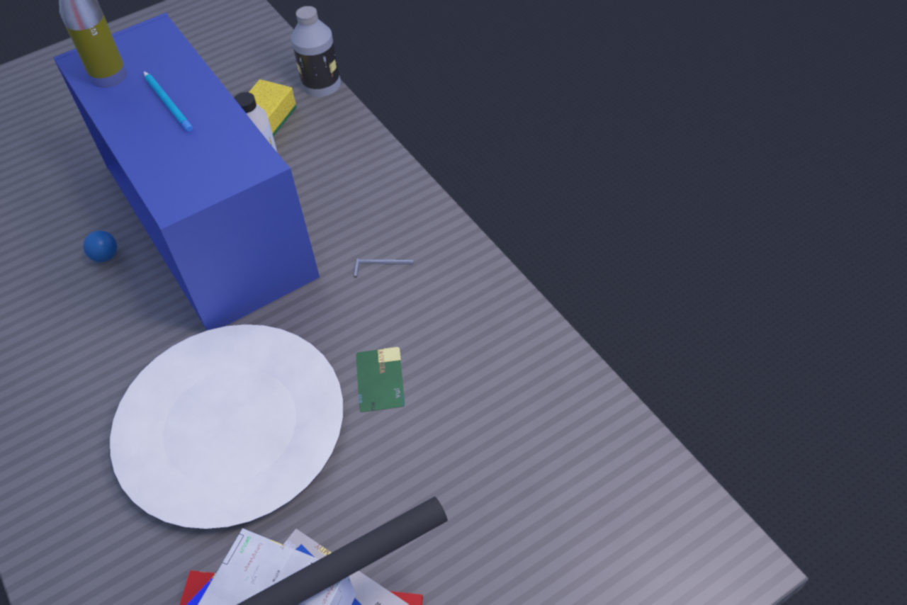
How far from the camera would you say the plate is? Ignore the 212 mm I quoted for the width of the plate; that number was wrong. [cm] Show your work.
Actual size ≈ 26.8 cm
Opposite edges: (118, 480), (334, 372)
Apparent size = √((334 - 118)² + (480 - 372)²) = 241 px
Focal length ≈ 910 px
Depth = focal length · actual size / apparent size = 910 · 26.8 / 241 = 101.2 cm
